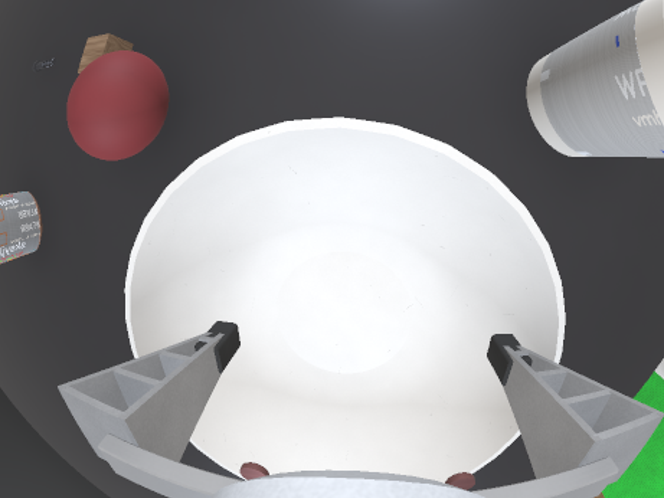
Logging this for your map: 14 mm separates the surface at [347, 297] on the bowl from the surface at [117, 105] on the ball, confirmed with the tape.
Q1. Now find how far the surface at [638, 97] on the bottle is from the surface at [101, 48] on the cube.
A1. 24.9 cm.

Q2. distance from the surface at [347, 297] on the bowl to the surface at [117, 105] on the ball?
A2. About 14.3 cm, going by the photo. Is 14 mm a typo?

